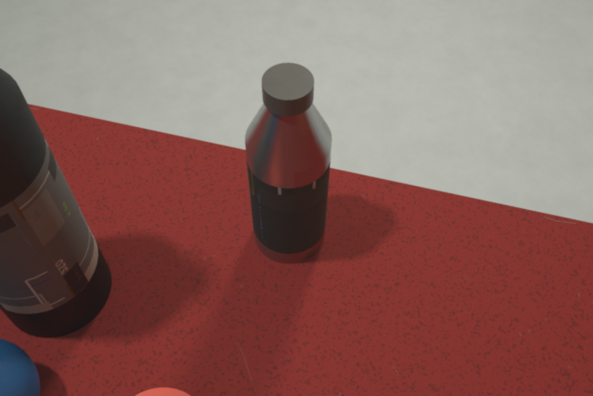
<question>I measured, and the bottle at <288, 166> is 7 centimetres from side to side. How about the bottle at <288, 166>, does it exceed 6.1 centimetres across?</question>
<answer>yes</answer>
